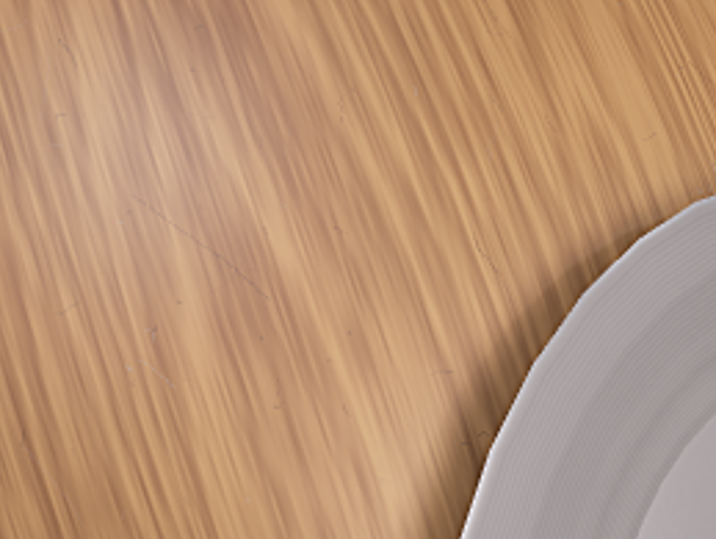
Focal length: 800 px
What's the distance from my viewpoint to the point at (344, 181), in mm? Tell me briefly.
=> 204 mm or so.
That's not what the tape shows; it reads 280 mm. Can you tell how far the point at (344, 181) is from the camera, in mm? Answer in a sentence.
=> It's 280 mm, as stated.
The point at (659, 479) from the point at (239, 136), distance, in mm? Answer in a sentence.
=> It comes to 193 mm.
